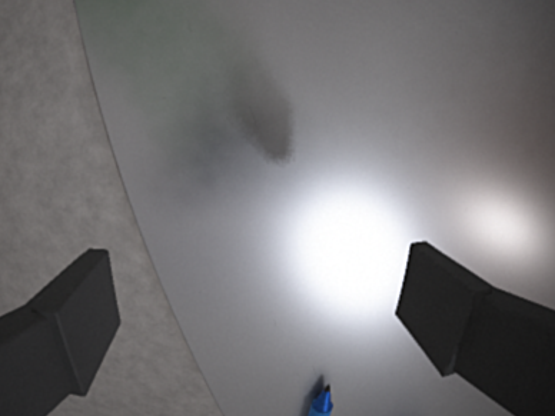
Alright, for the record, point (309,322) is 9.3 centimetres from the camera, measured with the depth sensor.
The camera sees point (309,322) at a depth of 9.3 centimetres.
